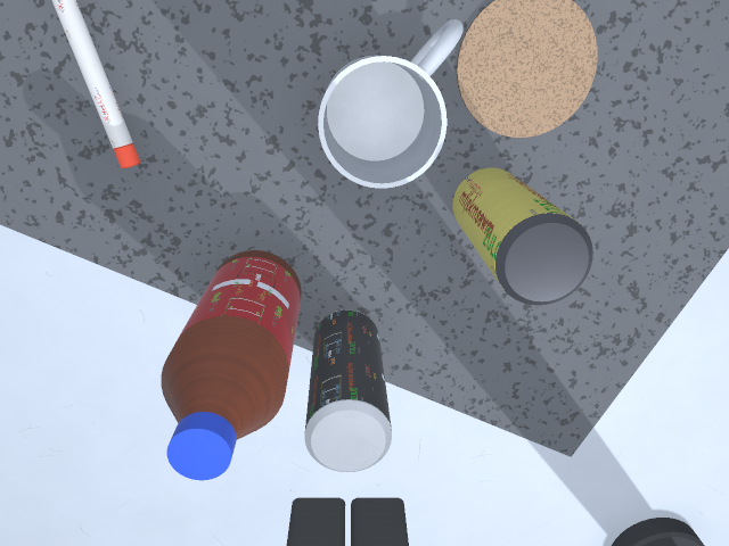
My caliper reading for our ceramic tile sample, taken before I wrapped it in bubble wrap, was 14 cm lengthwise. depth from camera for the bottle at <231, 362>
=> Depth: 29.6 cm.
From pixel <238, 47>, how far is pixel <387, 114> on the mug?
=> Just about 11 cm.
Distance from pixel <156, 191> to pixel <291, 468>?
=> roughly 27 cm
